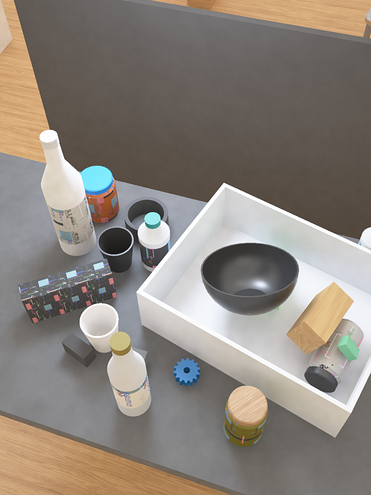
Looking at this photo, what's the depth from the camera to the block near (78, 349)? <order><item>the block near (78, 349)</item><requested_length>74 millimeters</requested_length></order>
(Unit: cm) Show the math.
Real size ≈ 6.4 cm
Edges: (64, 338), (92, 360)
Size in pixels = √((92 − 64)² + (360 − 338)²) = 36 px
Focal length ≈ 570 px
Depth = focal length × real size ÷ size in pixels = 570 × 6.4 ÷ 36 = 101.3 cm
